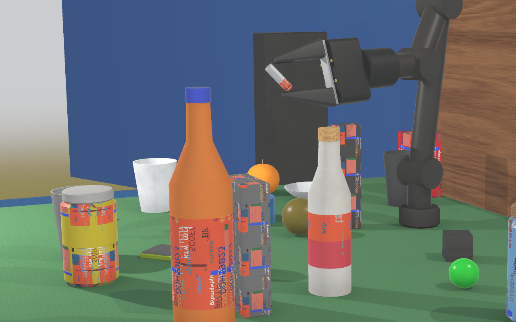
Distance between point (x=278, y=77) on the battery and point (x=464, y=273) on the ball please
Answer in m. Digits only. 0.421
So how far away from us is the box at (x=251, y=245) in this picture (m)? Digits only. 1.148
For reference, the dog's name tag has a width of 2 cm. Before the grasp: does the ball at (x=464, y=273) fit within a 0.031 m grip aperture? no
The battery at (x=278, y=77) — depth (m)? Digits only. 1.425
